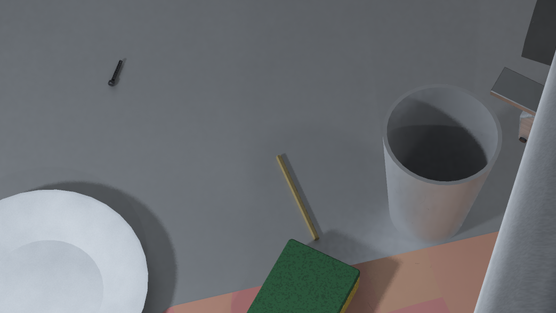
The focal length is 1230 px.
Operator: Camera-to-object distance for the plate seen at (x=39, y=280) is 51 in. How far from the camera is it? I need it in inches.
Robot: 51 in
